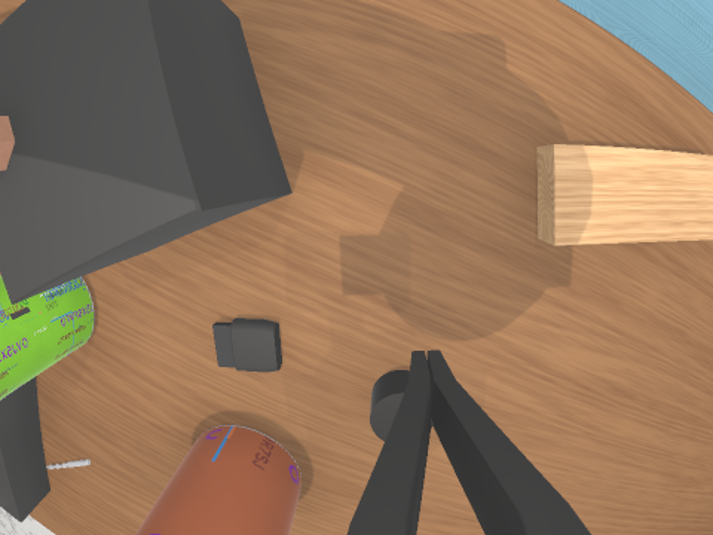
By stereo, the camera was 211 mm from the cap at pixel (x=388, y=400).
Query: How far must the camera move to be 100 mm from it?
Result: 111 mm
